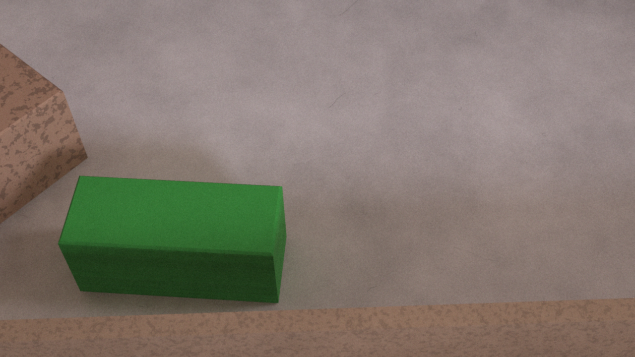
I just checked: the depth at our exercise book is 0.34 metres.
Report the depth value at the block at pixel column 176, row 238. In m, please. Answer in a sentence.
The camera is 0.33 m from the block at pixel column 176, row 238.
